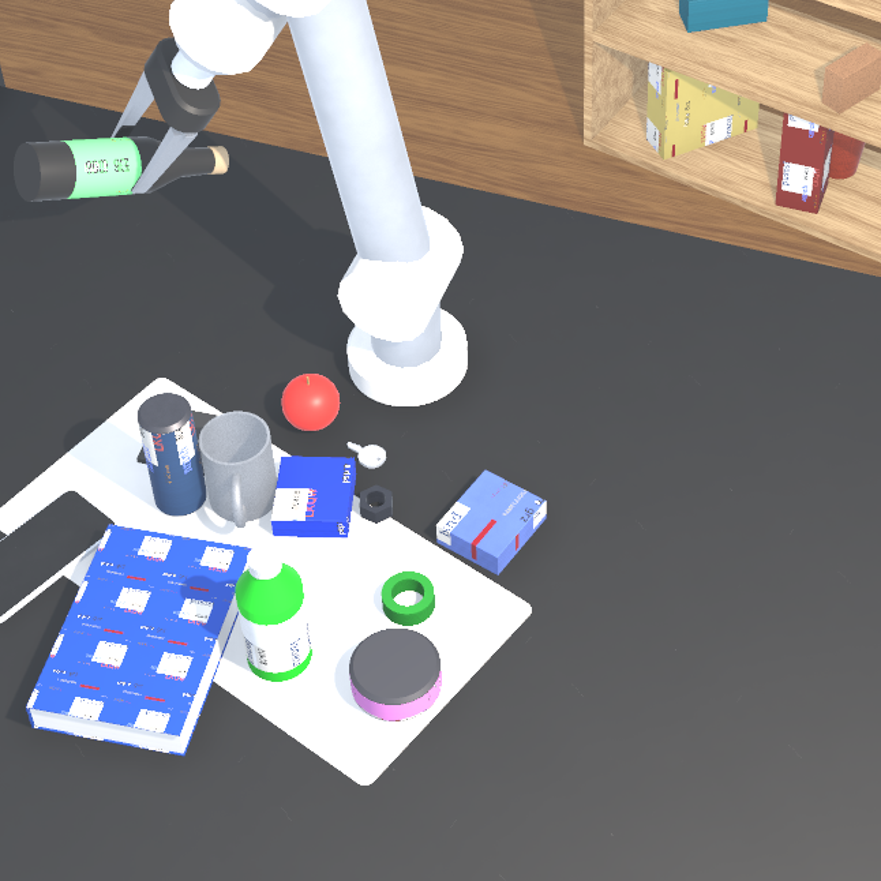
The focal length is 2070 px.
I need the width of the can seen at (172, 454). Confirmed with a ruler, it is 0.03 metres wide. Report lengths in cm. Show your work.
True size = 3.0 cm (from the question)
So the width is 3.0 cm.
